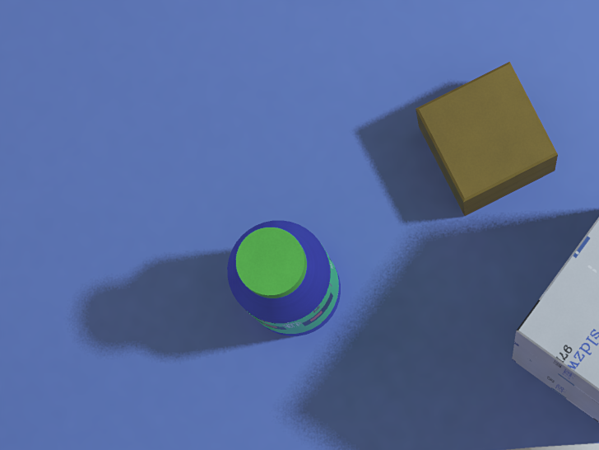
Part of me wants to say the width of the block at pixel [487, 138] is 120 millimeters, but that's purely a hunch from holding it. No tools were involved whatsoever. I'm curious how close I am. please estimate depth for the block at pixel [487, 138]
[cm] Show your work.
Actual size ≈ 5.2 cm
Endpoints: (437, 164), (535, 113)
Apparent size = √((535 − 437)² + (164 − 113)²) = 110 px
Focal length ≈ 2170 px
Distance from the camera = focal length × actual size / apparent size = 2170 × 5.2 / 110 = 102.6 cm
